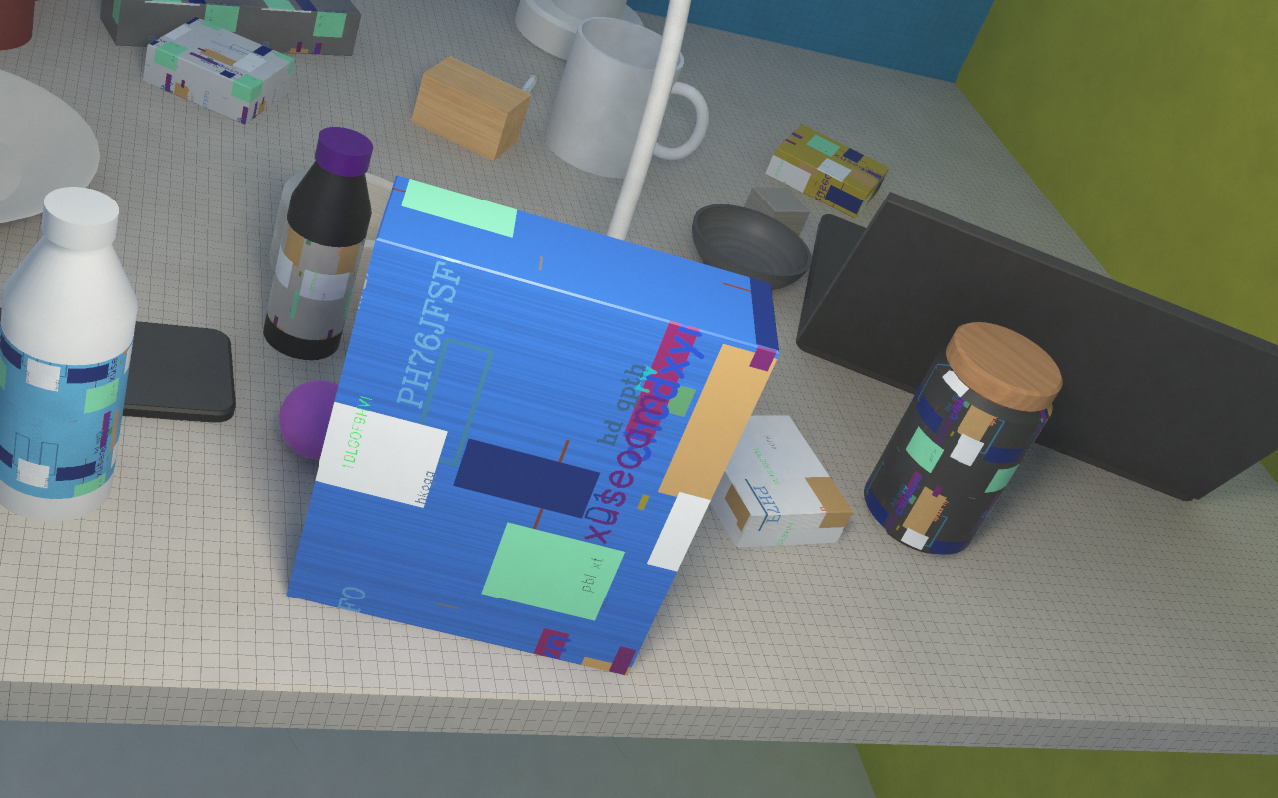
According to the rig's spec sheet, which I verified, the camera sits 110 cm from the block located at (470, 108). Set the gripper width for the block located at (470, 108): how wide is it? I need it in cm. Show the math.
Distance from the camera ≈ 110.0 cm (given)
Opposite edges: (421, 84), (519, 130)
Span in the image = √((519 - 421)² + (130 - 84)²) = 108 px
Focal length ≈ 1430 px
Physical span = distance from the camera × span in the image / focal length = 110.0 × 108 / 1430 = 8.3 cm
